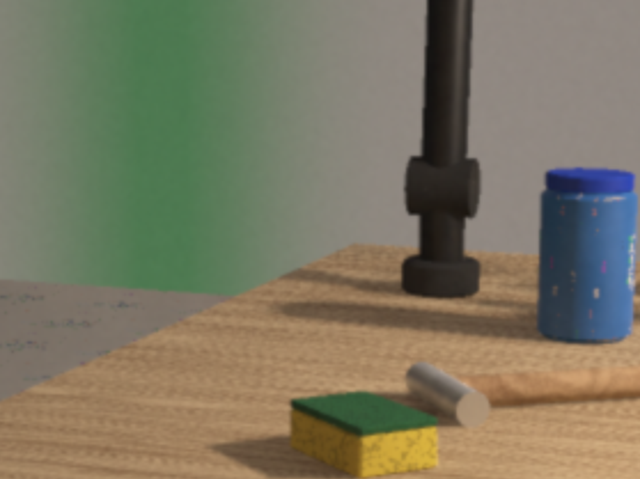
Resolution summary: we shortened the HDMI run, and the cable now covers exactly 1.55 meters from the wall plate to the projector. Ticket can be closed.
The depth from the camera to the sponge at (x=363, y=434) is 1.25 meters.
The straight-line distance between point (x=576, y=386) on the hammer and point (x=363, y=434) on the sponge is 0.28 meters.
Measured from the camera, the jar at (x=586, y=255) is 1.69 meters away.
